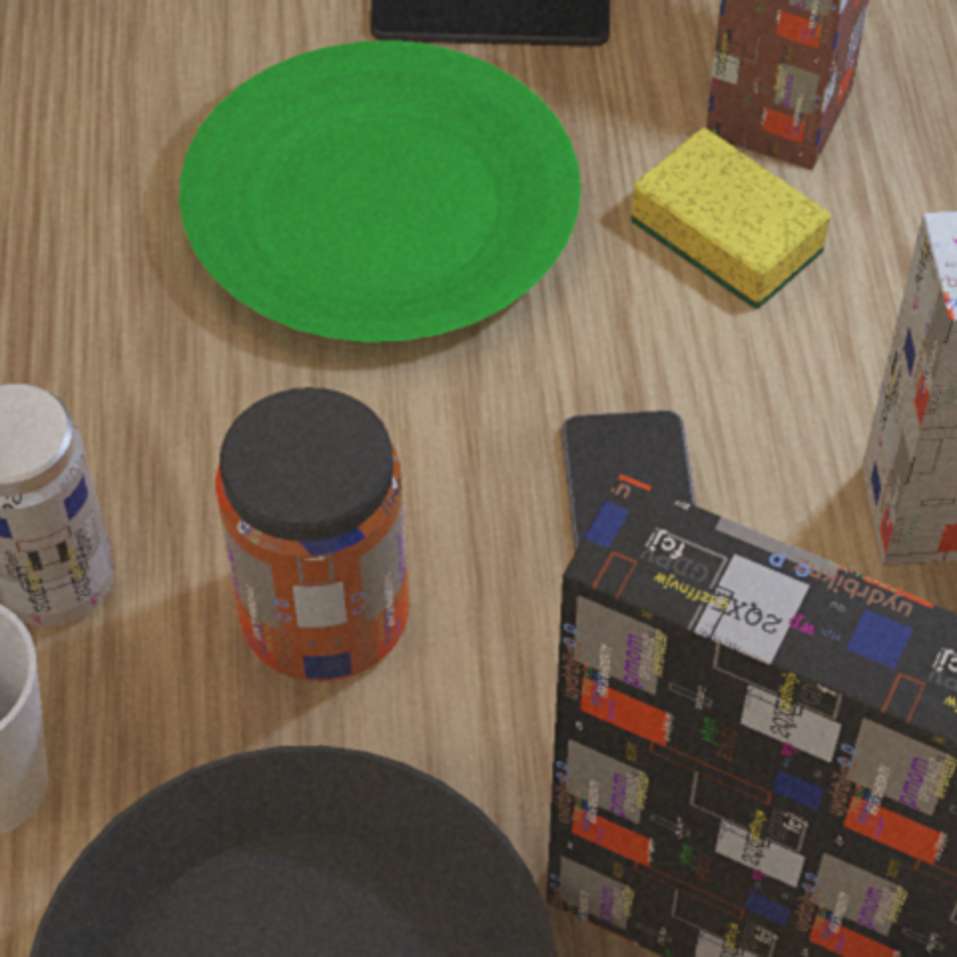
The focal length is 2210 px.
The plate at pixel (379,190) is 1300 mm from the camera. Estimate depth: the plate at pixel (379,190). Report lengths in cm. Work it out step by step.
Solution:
Depth = 130.0 cm (given)
No estimate is needed, so the answer is 130.0 cm.
